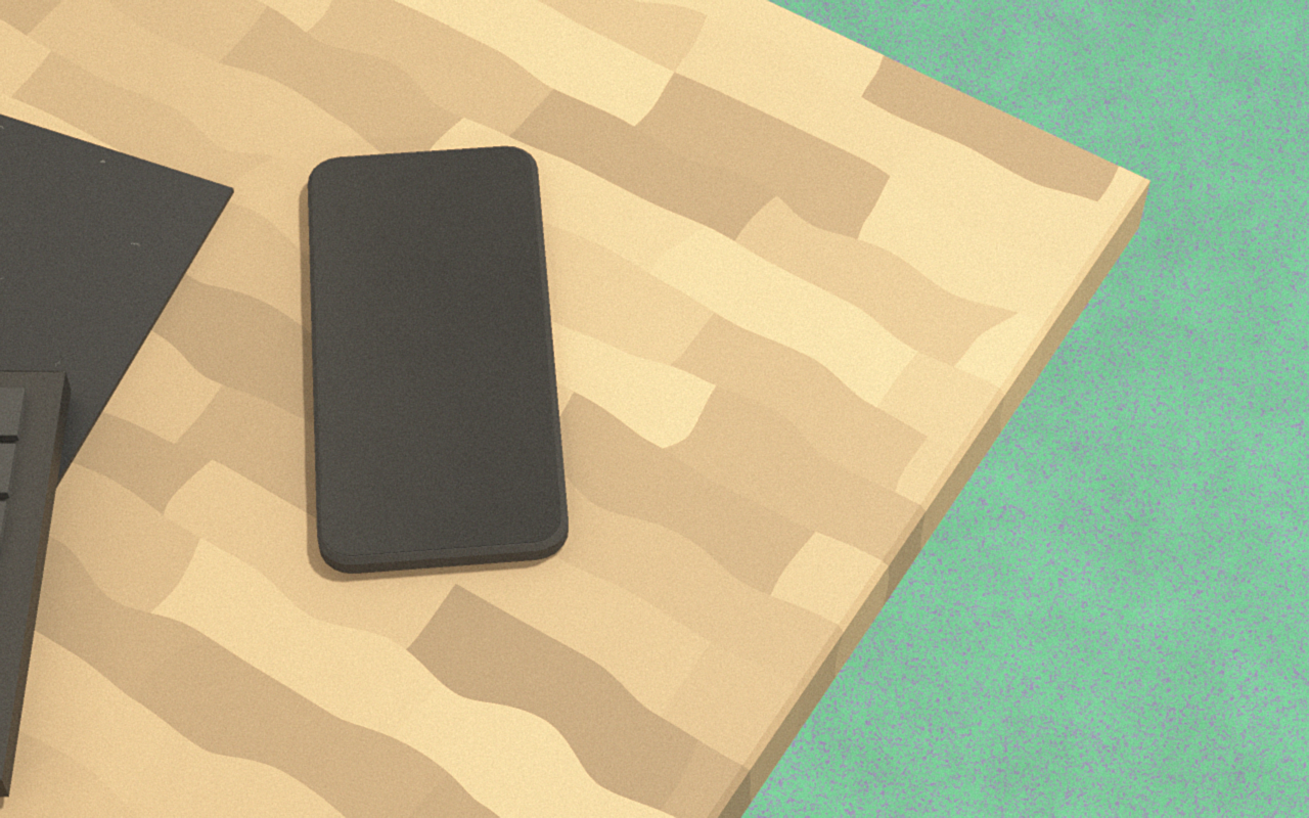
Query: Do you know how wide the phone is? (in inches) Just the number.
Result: 2.8
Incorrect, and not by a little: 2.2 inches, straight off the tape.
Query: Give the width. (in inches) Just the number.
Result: 2.2
